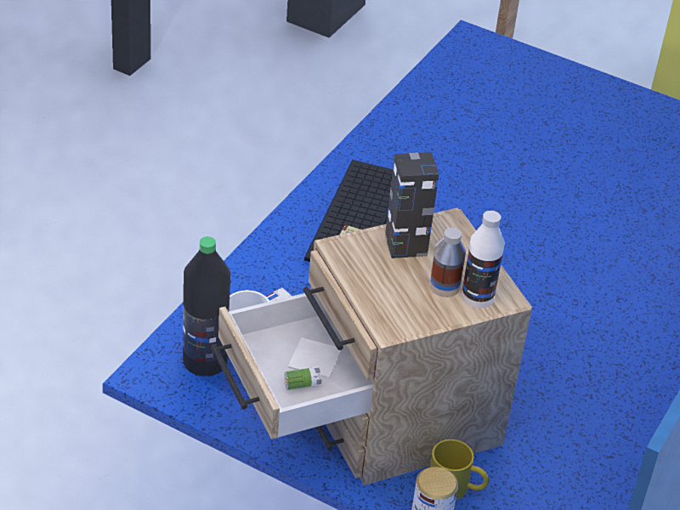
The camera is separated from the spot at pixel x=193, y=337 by 9.9 feet.
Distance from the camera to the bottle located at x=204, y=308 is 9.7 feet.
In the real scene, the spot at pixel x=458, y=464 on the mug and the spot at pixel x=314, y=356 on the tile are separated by 1.1 feet, point to point.
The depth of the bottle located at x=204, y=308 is 9.7 feet.
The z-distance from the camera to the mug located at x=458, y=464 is 9.6 feet.
